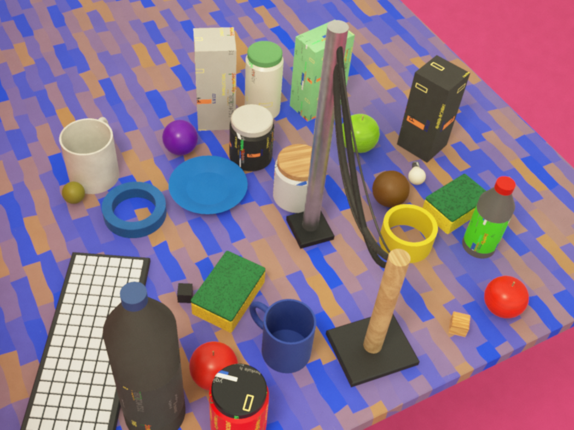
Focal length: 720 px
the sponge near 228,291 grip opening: 80 millimeters
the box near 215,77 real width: 73 millimeters
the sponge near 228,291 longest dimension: 120 millimeters
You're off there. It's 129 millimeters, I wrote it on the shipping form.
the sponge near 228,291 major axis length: 129 millimeters
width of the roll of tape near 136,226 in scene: 115 millimeters
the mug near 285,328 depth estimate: 1216 millimeters
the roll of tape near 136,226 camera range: 1320 millimeters
